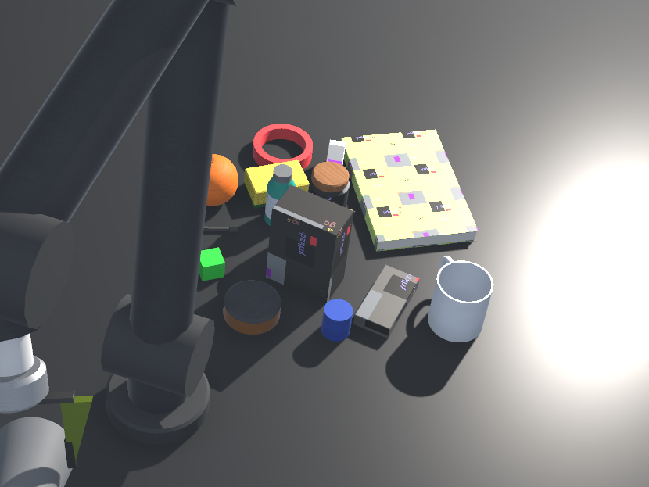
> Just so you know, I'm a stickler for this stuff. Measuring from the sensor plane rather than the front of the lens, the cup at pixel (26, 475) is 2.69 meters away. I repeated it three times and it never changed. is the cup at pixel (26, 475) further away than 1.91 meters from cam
Yes
